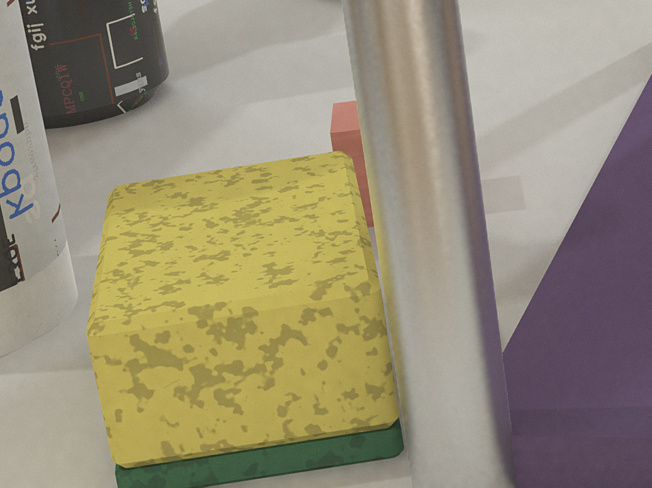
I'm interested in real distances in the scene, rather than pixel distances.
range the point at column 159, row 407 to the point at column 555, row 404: 7.4 centimetres
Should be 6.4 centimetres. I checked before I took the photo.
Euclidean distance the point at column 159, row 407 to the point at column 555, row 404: 6.4 centimetres
